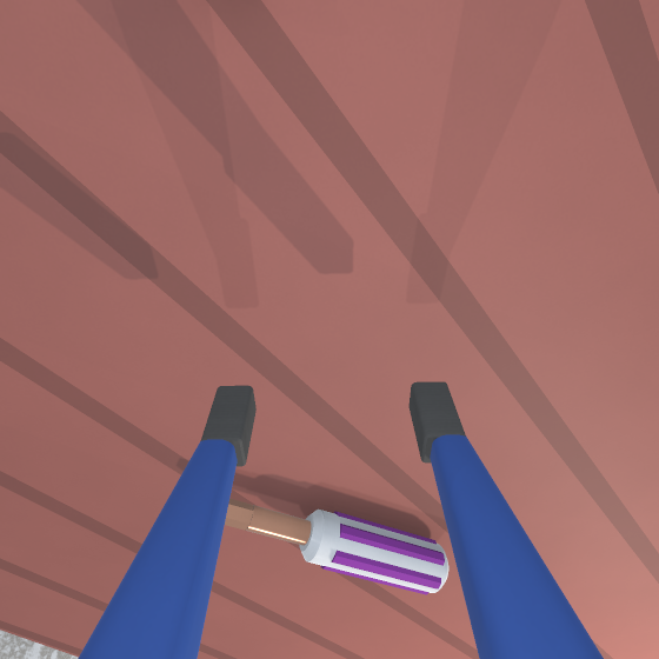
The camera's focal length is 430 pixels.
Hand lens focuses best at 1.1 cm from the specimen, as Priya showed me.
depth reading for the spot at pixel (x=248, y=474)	16.3 cm
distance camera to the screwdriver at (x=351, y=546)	16.2 cm
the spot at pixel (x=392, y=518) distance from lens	17.9 cm
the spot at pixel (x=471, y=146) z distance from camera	9.9 cm
